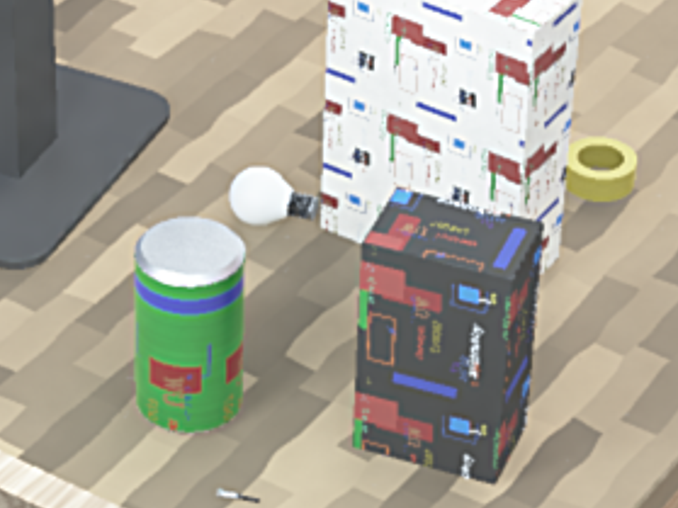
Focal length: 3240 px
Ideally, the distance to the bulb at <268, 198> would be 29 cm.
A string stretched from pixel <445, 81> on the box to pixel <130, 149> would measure 27 cm.
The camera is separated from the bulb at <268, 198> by 213 cm.
